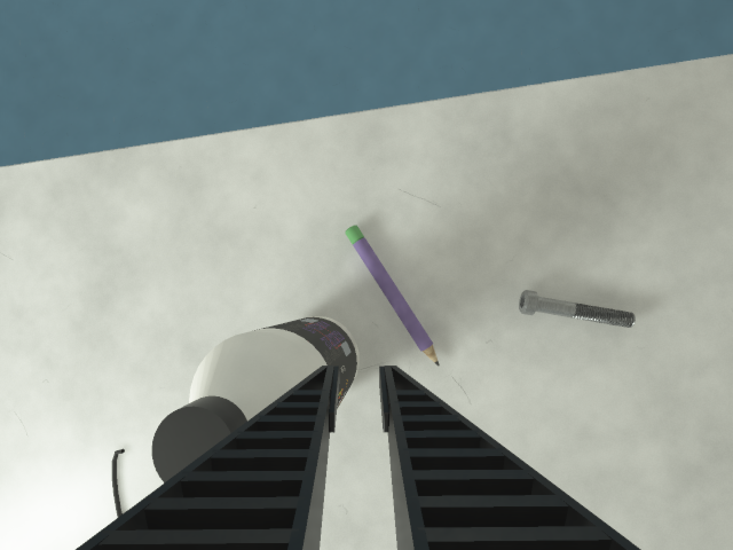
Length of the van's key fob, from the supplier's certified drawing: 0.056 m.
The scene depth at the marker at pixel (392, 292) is 0.289 m.
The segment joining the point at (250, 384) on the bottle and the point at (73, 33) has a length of 1.692 m.
